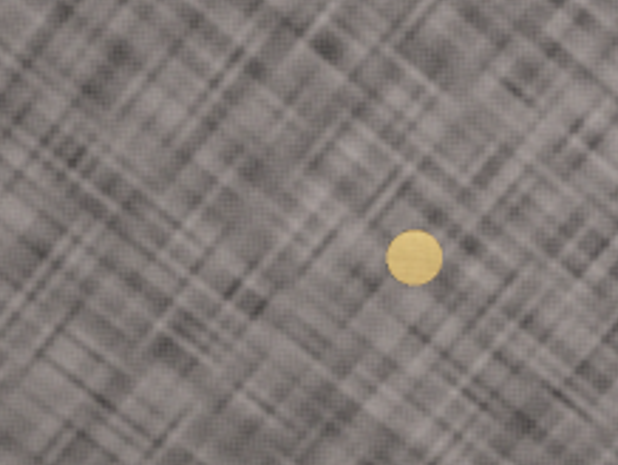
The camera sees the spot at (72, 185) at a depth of 336 millimetres.
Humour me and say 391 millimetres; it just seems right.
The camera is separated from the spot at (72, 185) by 336 millimetres.
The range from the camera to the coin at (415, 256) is 328 millimetres.
